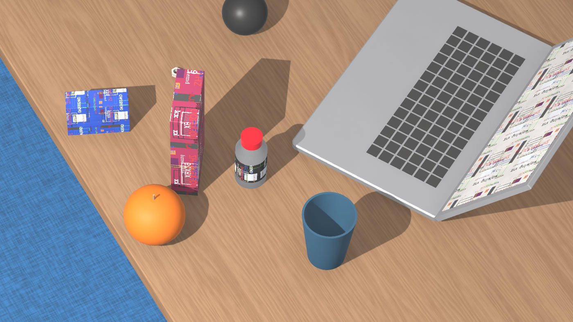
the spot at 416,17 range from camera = 3.37 m
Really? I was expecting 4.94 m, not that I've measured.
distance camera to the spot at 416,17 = 3.37 m
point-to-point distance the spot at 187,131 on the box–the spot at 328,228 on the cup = 0.24 m
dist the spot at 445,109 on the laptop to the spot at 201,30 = 0.38 m
